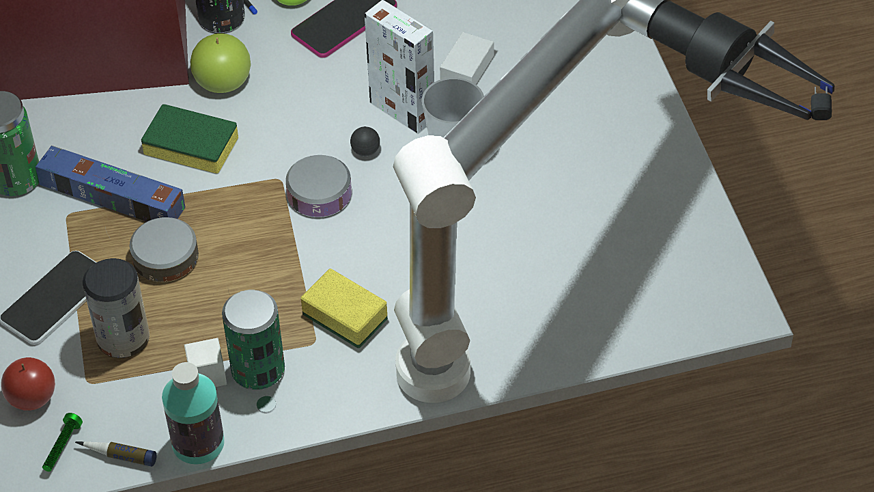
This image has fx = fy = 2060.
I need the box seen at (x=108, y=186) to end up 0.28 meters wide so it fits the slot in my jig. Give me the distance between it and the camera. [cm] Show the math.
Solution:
True size ≈ 5.3 cm
Opposite edges: (104, 206), (117, 167)
Apparent size = √((117 - 104)² + (206 - 167)²) = 41 px
Depth = focal length · true size / apparent size = 2060 · 5.3 / 41 = 266.3 cm
